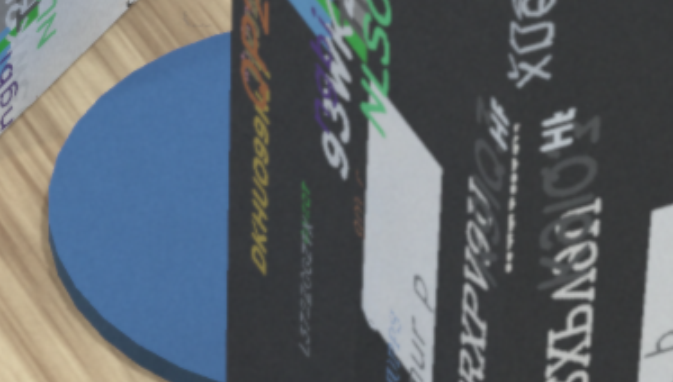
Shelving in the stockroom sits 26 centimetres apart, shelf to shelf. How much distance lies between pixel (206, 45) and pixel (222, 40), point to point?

0.3 centimetres

